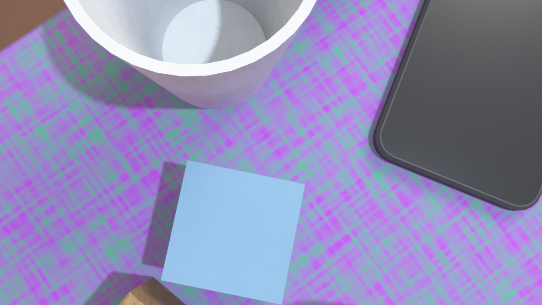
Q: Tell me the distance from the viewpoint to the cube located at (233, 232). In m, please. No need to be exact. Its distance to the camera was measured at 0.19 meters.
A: 0.19 meters
